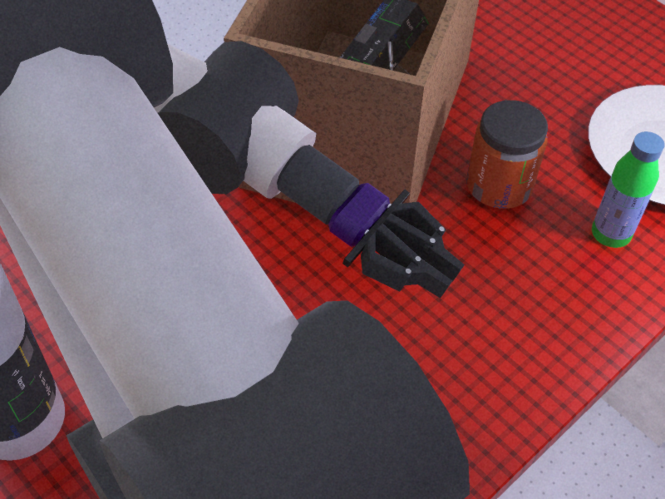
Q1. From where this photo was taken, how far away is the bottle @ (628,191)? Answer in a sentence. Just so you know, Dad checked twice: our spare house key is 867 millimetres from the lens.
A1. I'd estimate 954 millimetres.

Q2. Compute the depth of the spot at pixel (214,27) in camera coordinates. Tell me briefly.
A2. Approximately 2610 millimetres.

